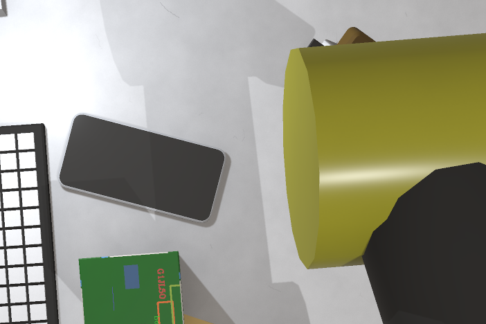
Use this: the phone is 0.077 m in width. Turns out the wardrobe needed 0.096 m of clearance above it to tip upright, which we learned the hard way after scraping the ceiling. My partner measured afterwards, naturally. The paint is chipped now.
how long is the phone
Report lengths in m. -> 0.158
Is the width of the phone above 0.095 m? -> no
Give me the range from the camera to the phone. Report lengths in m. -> 0.8
